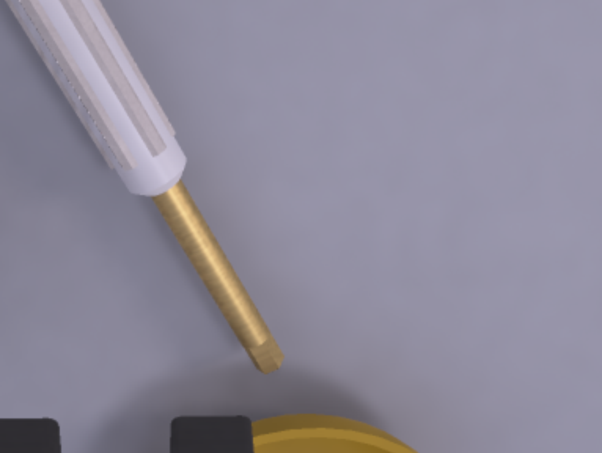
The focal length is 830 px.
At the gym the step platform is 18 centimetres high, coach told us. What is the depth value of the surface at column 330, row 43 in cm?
About 19 centimetres.
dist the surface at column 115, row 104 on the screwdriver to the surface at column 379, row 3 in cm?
About 6 centimetres.
